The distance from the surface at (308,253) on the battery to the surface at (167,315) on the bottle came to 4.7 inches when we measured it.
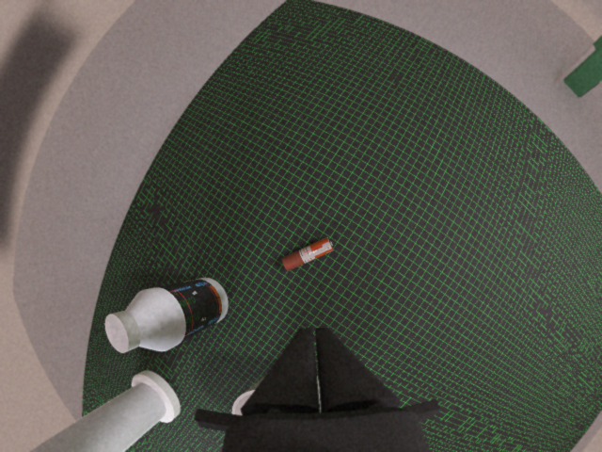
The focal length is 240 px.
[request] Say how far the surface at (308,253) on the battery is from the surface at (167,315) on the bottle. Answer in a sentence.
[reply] A string stretched from the surface at (308,253) on the battery to the surface at (167,315) on the bottle would measure 4.7 inches.
